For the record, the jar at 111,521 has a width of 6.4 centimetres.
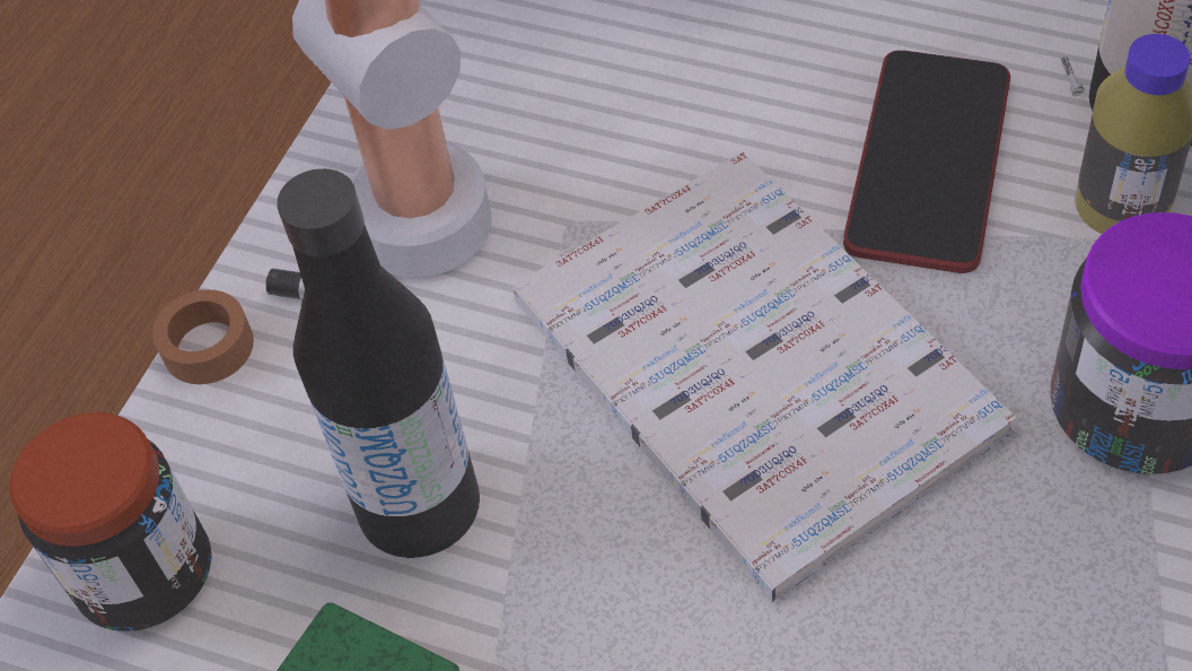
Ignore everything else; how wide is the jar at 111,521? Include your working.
Real size ≈ 6.4 cm (given)
So the width is 6.4 cm.
